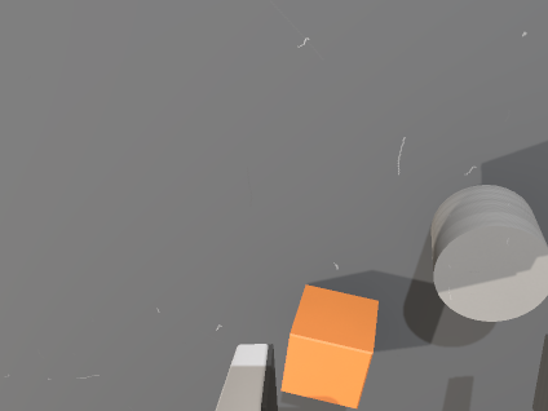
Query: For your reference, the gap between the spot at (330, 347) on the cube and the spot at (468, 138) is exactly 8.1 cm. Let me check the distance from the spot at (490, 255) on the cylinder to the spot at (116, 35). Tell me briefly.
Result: 13.2 cm
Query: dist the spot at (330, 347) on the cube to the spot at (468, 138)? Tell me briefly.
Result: 8.1 cm
